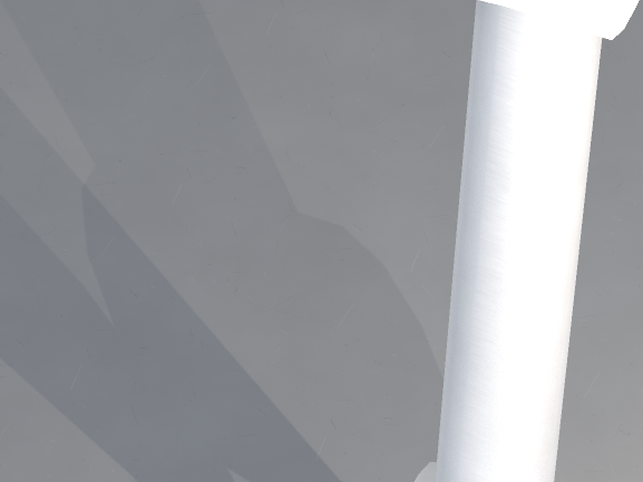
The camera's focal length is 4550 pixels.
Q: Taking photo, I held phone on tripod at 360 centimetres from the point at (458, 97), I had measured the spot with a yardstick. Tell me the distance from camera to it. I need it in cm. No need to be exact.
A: 360 centimetres.
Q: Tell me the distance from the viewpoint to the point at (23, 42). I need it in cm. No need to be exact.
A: It's 365 centimetres away.
